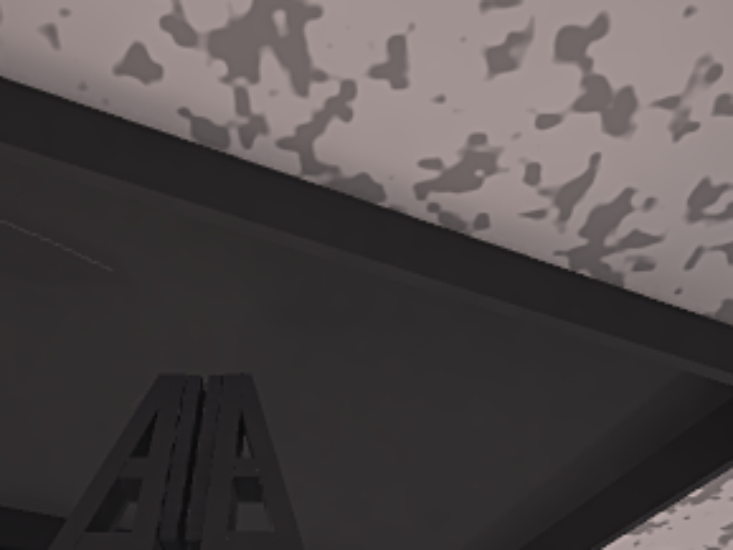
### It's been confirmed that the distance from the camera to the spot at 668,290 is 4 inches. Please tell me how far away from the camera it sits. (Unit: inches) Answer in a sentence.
Along the camera's viewing axis, the spot at 668,290 is 4 inches out.

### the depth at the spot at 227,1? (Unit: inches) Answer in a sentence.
The camera sees the spot at 227,1 at a depth of 3 inches.

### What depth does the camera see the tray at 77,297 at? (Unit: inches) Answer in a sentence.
The depth of the tray at 77,297 is 4 inches.

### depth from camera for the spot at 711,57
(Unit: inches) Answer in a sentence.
The distance between the lens and the spot at 711,57 is 3 inches.

